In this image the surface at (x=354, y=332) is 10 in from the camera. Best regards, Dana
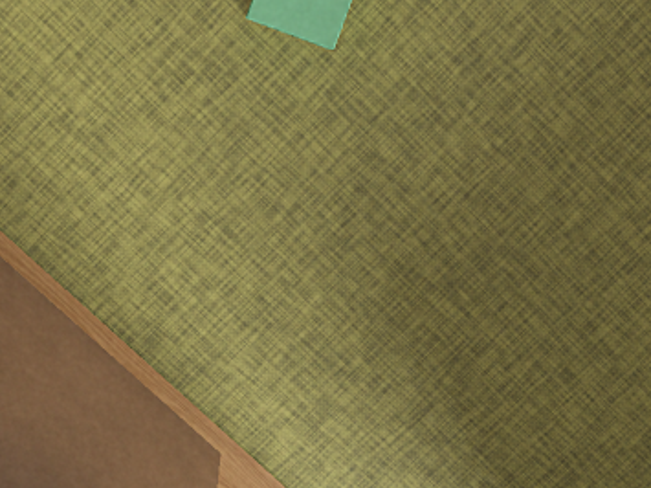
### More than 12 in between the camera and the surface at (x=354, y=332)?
No

